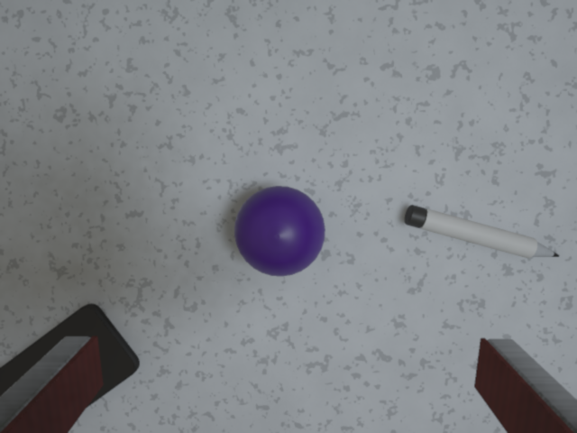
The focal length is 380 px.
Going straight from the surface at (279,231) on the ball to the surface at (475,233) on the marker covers 157 mm.
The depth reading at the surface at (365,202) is 310 mm.
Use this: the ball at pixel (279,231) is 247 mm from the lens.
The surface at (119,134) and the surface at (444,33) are 274 mm apart.
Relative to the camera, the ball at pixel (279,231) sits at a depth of 247 mm.
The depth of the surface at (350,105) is 305 mm.
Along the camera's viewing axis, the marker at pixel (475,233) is 293 mm out.
